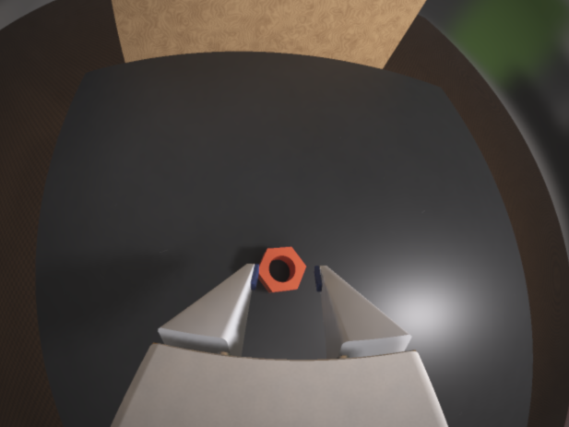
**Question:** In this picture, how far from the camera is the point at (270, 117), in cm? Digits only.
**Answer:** 25

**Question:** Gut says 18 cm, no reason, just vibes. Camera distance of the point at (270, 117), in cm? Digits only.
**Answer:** 25

